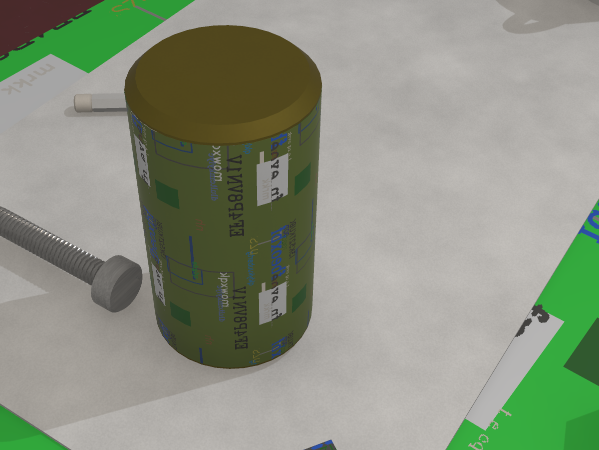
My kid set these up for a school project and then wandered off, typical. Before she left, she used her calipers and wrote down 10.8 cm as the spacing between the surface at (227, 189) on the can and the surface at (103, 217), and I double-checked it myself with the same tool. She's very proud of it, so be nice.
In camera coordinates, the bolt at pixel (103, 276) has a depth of 26.7 cm.
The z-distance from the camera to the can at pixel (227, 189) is 21.1 cm.
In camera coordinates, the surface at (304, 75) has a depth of 21.6 cm.
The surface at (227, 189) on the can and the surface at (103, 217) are 10.8 cm apart.
